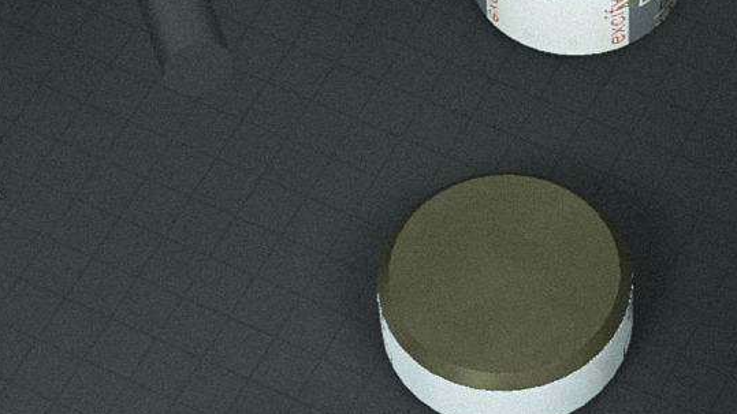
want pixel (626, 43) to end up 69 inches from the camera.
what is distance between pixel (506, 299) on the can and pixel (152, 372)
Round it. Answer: 5 inches.
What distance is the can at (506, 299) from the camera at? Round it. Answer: 42 inches.
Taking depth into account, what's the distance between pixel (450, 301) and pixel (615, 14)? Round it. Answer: 5 inches.
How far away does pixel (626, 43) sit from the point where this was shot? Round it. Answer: 45 inches.
